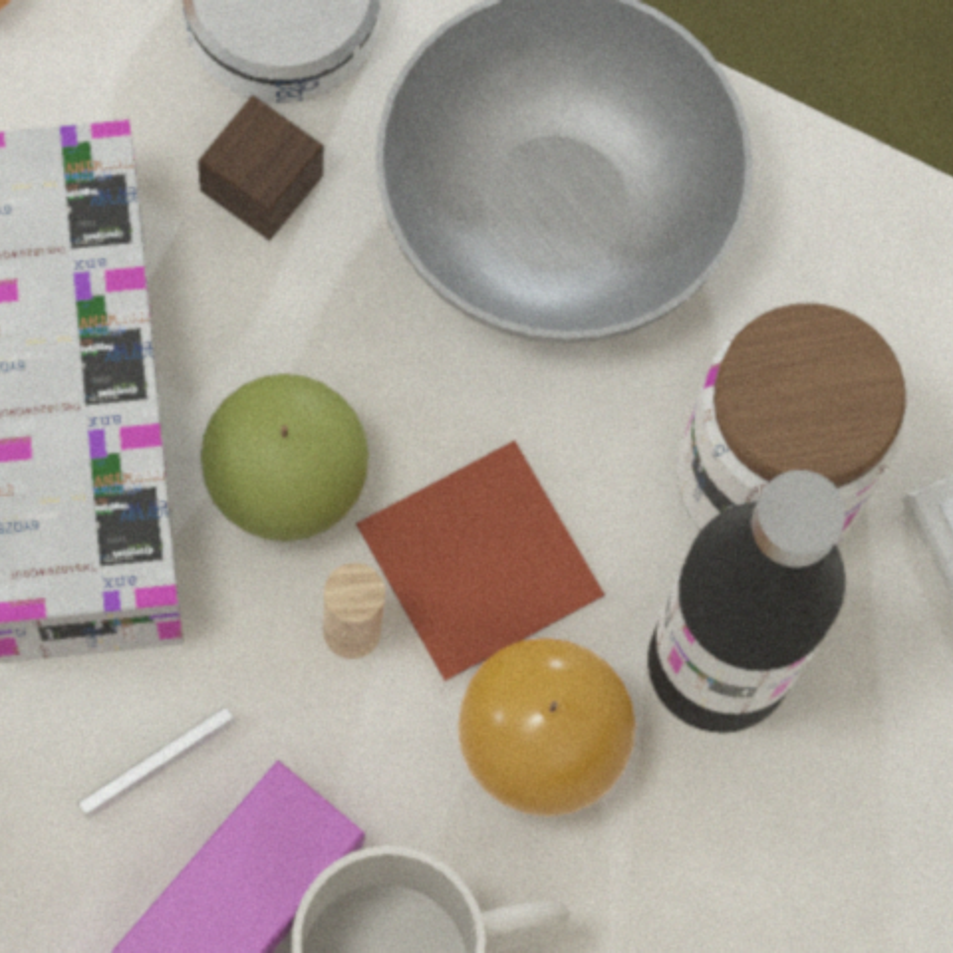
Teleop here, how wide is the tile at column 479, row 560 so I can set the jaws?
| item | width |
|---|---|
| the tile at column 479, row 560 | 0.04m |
0.04m.
